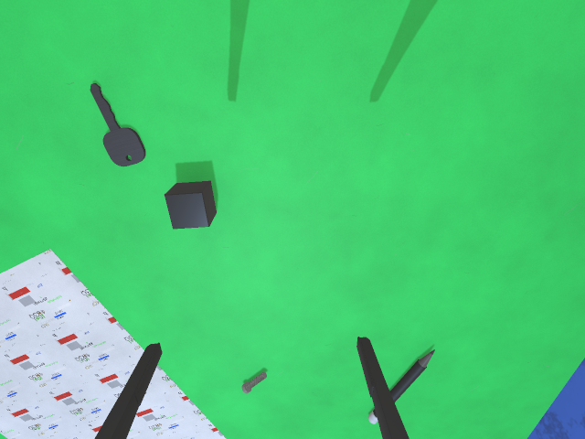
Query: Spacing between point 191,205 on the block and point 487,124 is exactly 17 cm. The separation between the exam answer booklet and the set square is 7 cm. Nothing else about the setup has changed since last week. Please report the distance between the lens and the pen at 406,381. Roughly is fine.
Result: 25 cm.
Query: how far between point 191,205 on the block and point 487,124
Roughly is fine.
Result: 17 cm.
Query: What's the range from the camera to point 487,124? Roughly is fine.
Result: 17 cm.
